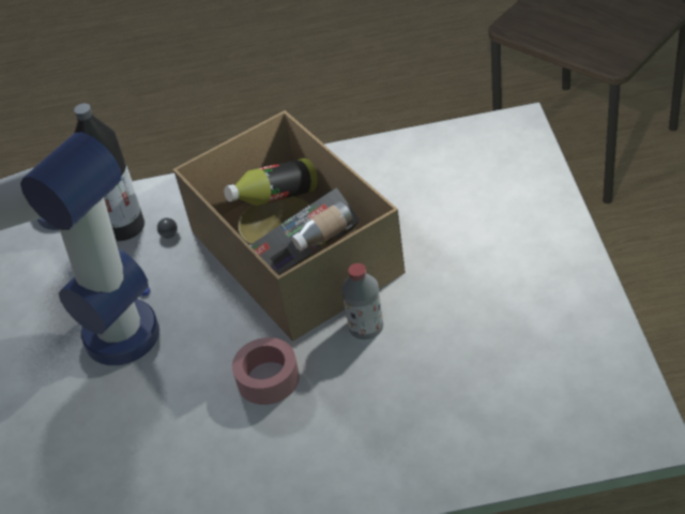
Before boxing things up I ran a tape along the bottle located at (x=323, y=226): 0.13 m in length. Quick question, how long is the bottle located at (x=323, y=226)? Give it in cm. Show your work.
Actual span ≈ 13.0 cm (as stated)
So the length is 13.0 cm.
